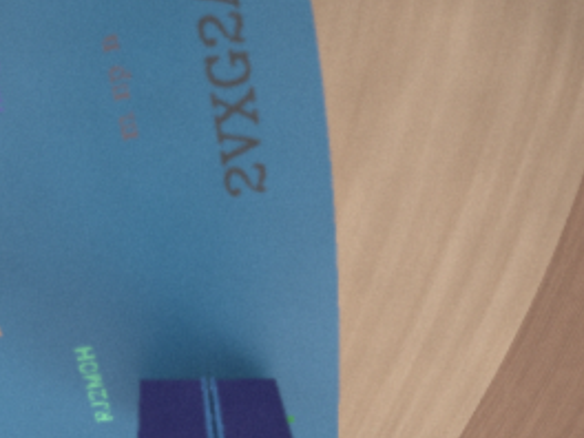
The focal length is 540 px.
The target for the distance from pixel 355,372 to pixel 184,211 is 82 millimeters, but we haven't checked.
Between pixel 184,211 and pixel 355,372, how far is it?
71 millimeters

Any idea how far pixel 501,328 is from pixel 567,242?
922 millimeters

